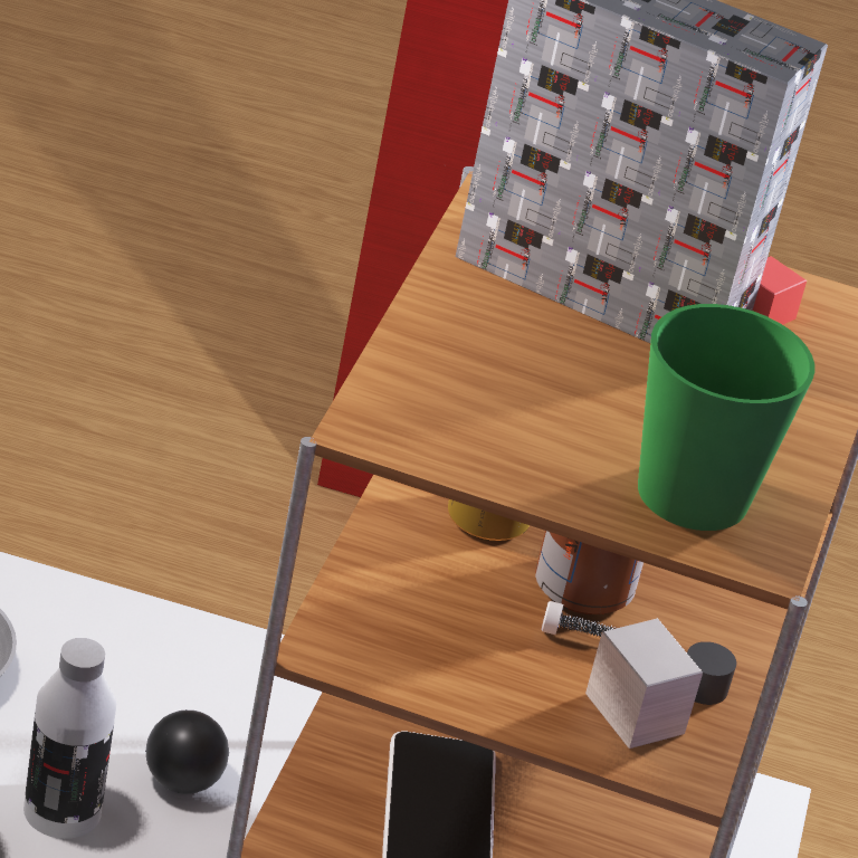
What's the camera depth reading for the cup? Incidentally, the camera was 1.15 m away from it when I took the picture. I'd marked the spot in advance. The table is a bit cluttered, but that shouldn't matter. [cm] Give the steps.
Distance = 115.0 cm, as given
So the depth is 115.0 cm.
